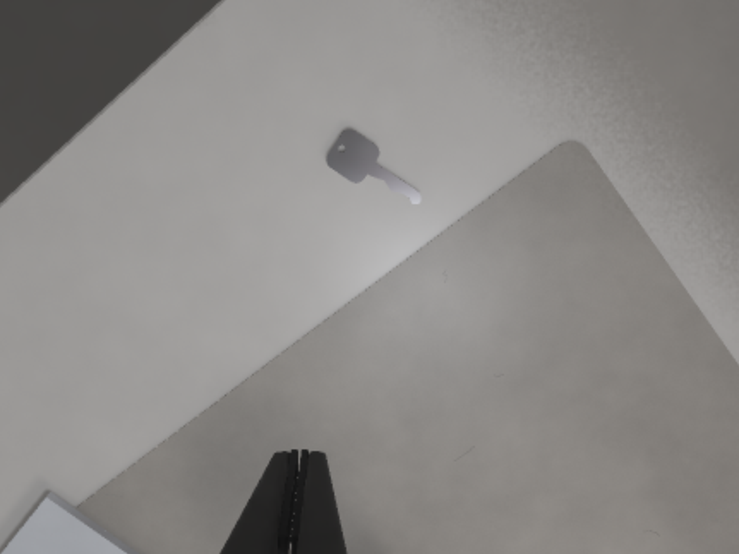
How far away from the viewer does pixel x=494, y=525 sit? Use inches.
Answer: About 18.8 in.
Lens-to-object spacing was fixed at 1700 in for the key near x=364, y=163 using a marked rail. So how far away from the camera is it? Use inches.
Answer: That 1700 in doesn't fit this picture. I'd estimate 16.7 in.
